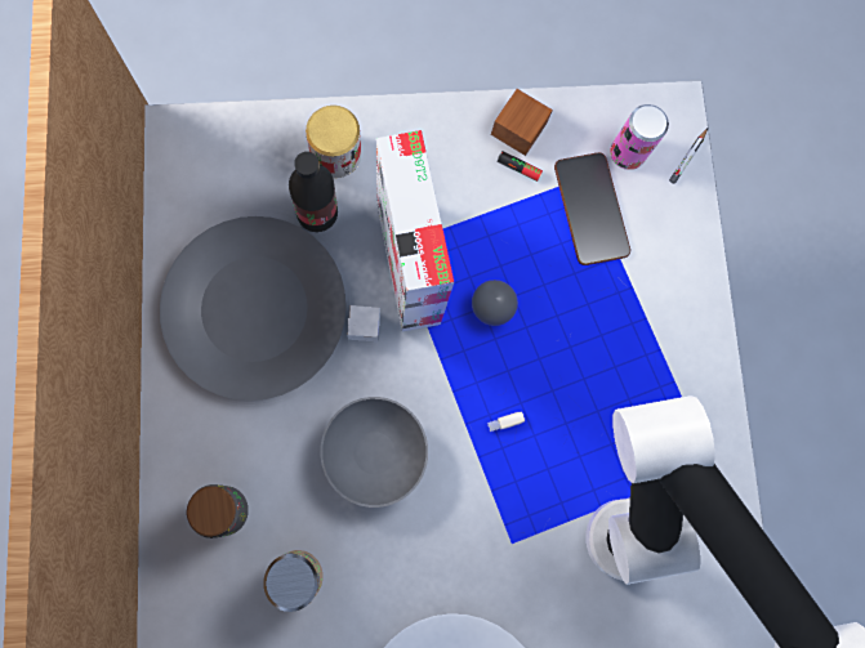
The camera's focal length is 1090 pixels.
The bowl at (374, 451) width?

14 cm

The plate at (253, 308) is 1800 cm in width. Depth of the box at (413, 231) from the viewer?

124 cm

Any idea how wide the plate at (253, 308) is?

That 1800 cm doesn't fit this picture. I'd estimate 25 cm.

